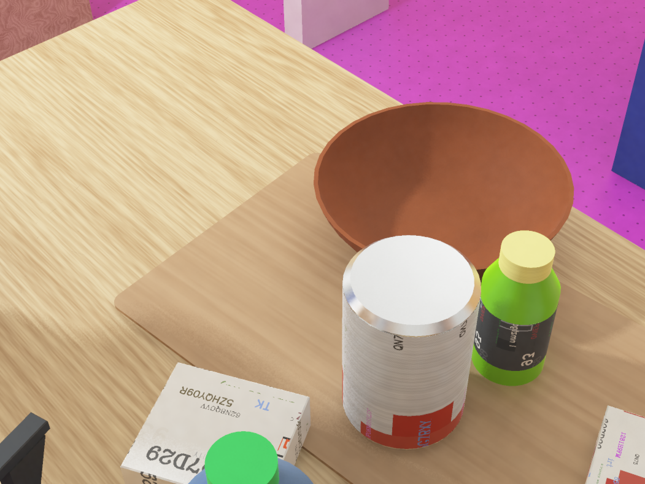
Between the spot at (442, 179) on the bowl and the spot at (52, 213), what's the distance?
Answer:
It's about 29.6 cm.
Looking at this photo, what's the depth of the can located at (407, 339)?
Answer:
50 cm, roughly.
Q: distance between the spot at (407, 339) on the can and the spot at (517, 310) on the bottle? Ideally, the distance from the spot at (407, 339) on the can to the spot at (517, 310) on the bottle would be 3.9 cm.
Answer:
That's roughly 9 cm.
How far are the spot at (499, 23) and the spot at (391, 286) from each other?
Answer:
Around 225.5 cm, point to point.
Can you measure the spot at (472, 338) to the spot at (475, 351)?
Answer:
It's about 8.1 cm.
